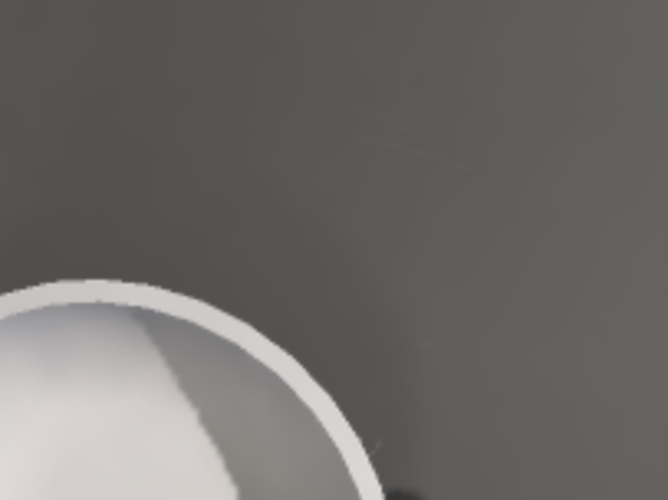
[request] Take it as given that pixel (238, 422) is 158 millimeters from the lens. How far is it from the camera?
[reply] 158 millimeters
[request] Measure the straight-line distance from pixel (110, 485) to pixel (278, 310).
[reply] around 39 millimeters
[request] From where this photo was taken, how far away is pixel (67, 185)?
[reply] around 165 millimeters
